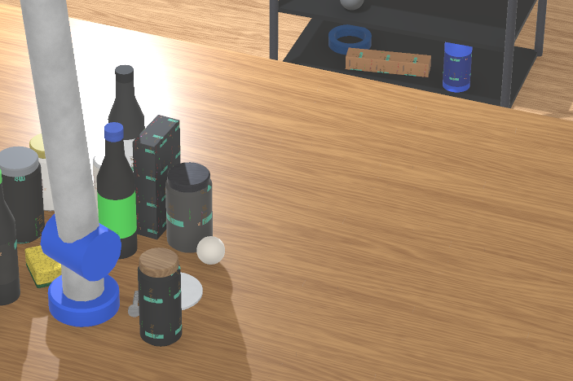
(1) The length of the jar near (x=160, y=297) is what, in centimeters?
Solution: I'd say 15cm.
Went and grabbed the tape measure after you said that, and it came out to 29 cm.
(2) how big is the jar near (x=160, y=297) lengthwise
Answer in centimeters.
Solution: I'll go with the given 29cm.
